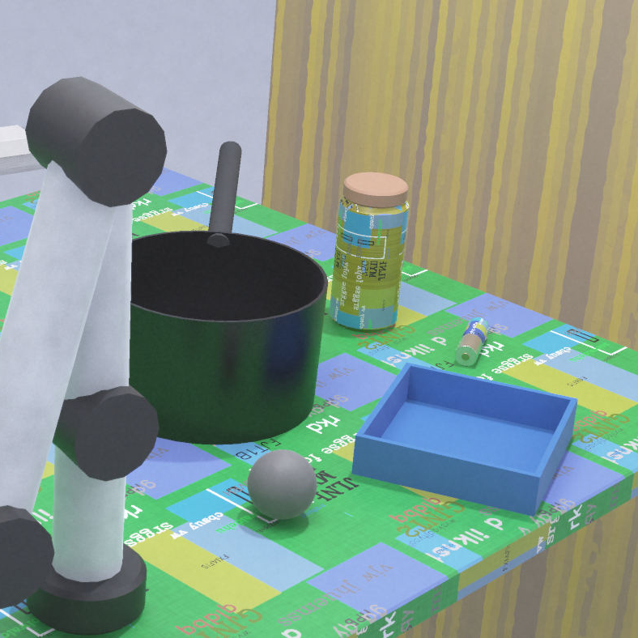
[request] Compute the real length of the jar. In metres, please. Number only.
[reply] 0.15
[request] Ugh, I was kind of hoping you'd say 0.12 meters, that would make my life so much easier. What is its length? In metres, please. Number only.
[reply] 0.15
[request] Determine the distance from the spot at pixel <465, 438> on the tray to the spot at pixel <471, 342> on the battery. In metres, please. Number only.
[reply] 0.16
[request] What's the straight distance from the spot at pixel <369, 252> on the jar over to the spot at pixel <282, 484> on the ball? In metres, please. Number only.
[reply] 0.38
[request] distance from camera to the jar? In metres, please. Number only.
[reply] 1.77
